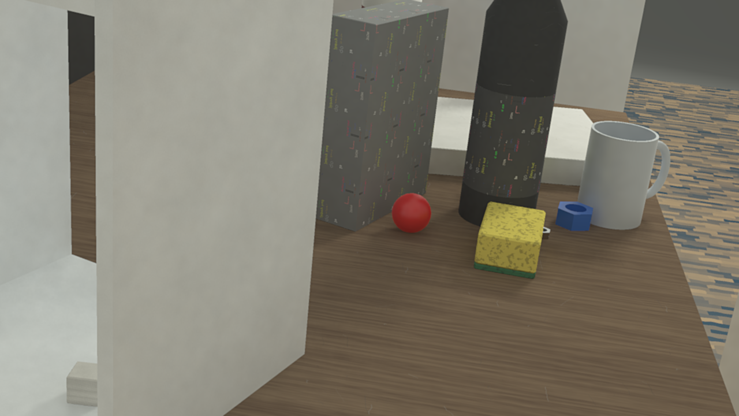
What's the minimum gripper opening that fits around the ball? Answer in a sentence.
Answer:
The true width of the ball is 1.7 inches.
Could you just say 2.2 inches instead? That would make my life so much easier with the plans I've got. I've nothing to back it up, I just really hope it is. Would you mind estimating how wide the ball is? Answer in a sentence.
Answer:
The width across the ball works out to 1.7 inches.
